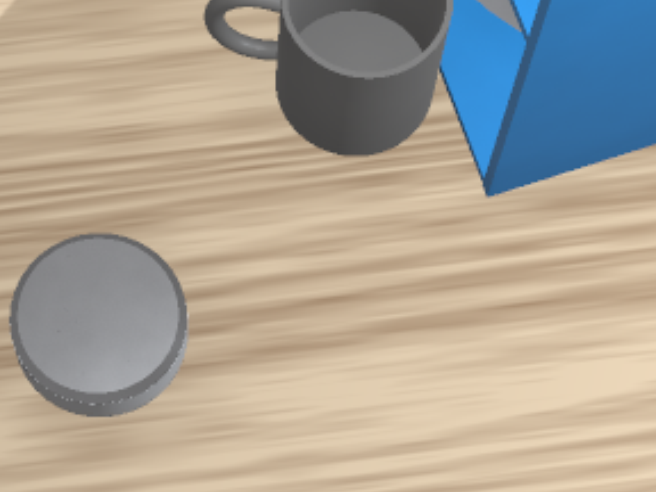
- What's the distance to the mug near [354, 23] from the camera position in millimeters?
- Somewhere near 1258 mm.
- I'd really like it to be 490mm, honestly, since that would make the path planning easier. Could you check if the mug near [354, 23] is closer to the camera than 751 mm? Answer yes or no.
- no
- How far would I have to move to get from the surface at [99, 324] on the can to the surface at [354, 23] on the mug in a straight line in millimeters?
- They're about 212 mm apart.
